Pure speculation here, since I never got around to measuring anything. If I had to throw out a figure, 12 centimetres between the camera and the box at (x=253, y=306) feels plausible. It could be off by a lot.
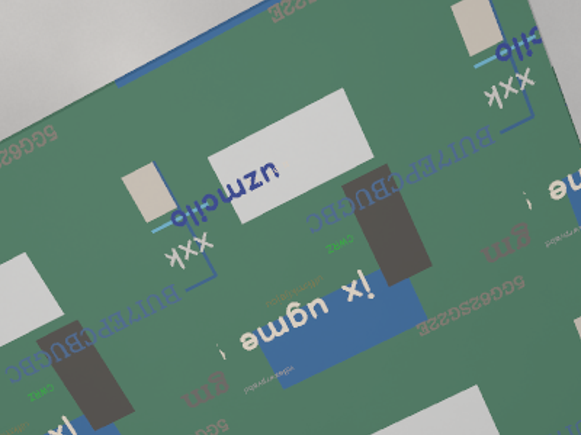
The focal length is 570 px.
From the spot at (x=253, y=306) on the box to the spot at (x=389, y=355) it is 4 centimetres.
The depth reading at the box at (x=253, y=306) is 14 centimetres.
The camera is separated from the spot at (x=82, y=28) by 17 centimetres.
